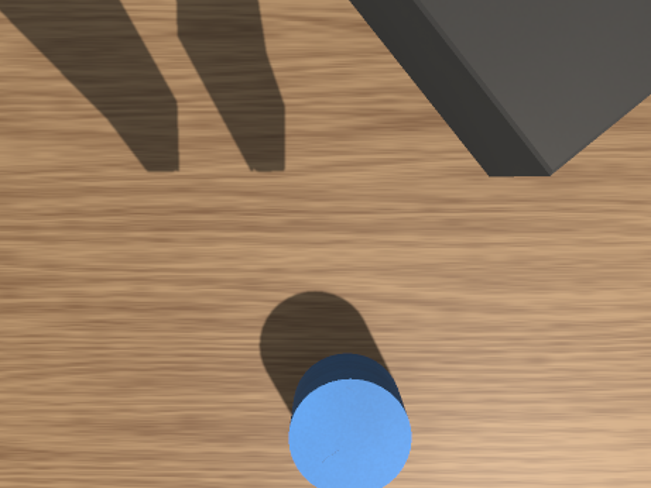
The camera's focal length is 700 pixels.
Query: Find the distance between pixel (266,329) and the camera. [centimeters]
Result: 19.4
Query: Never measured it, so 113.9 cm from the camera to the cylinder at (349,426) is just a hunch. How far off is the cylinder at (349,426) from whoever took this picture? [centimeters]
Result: 17.1
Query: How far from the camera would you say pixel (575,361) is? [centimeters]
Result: 19.5
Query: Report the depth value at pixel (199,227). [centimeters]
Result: 19.2
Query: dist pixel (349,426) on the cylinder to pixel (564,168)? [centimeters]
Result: 9
